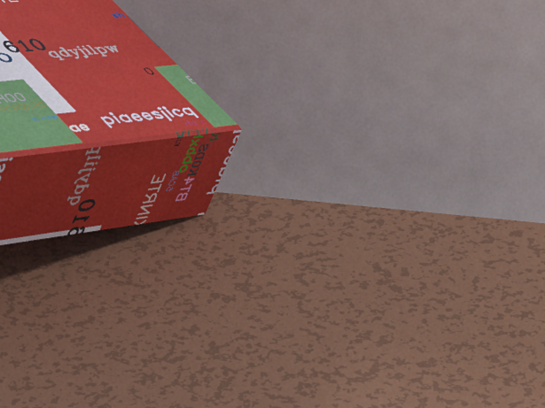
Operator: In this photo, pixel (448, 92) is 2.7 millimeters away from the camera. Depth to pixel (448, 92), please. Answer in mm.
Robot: About 662 millimeters, going by the photo. Is 2.7 millimeters a typo?
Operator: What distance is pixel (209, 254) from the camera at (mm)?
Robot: About 595 millimeters
